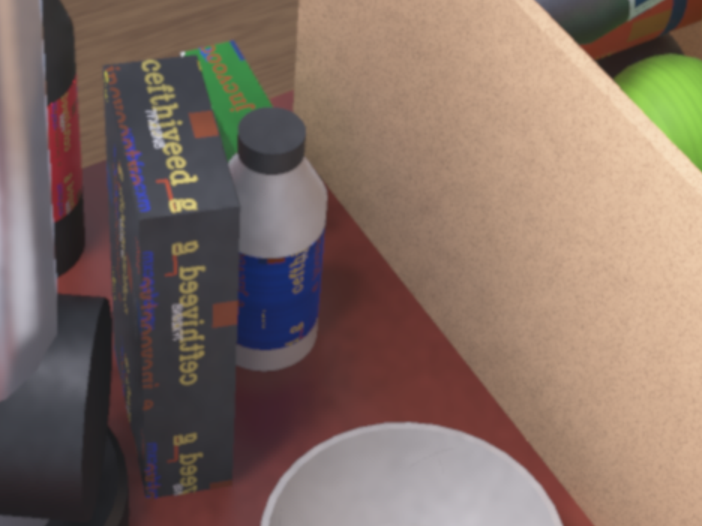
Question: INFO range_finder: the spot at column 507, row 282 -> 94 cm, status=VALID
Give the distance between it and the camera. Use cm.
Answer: 94

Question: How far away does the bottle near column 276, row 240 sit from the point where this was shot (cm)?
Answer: 92.9

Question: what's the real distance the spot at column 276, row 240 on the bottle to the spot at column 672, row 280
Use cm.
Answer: 20.9

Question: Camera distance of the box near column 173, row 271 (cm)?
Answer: 82.4

